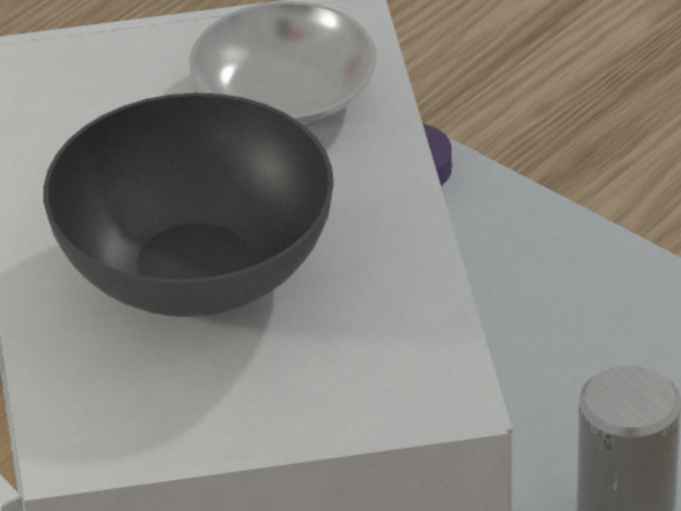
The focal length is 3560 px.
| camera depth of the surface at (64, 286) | 7 feet |
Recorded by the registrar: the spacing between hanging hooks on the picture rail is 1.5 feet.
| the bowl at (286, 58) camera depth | 7.5 feet |
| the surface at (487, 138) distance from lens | 11.9 feet |
